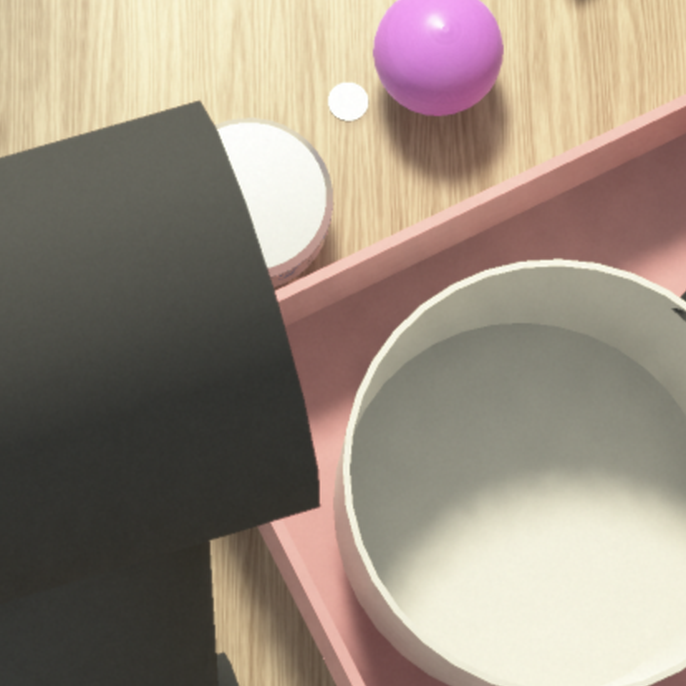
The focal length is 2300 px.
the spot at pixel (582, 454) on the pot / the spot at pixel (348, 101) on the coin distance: 219 millimeters
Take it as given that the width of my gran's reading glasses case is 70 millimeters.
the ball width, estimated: 64 millimeters
